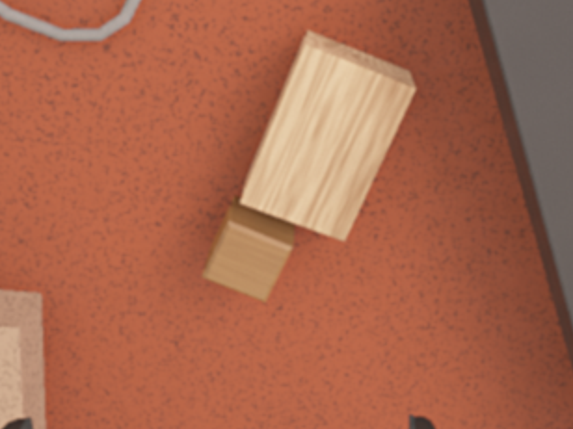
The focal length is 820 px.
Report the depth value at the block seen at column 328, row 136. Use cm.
29.2
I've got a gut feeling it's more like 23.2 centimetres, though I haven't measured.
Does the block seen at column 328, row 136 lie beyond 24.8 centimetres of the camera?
Yes
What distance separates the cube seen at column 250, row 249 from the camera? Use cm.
31
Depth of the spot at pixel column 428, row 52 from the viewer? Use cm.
30.1
